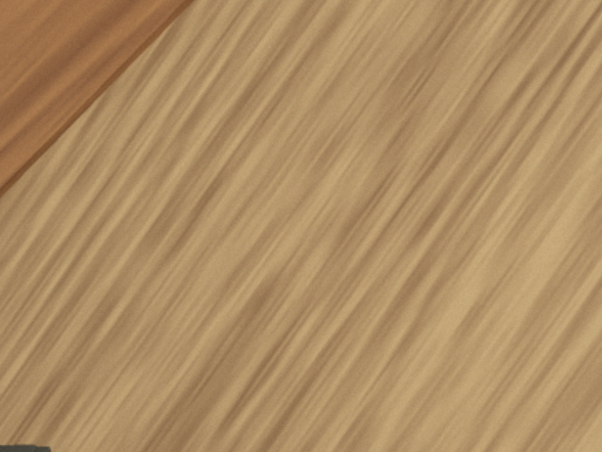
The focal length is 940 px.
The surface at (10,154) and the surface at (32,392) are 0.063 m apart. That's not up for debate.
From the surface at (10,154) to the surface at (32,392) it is 0.063 m.
